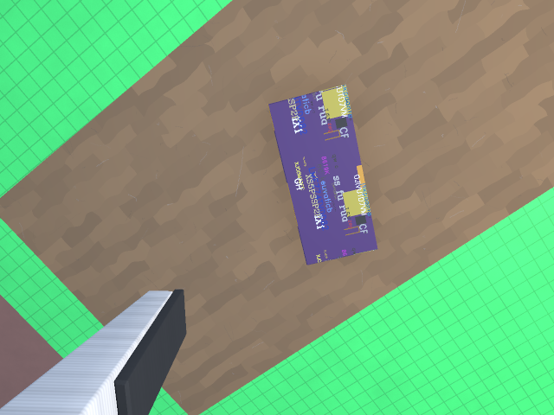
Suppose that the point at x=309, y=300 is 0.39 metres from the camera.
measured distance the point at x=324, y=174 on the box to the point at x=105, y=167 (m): 0.22
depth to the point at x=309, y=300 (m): 0.39
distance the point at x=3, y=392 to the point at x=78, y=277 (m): 1.64
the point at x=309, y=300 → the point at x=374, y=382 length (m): 0.13
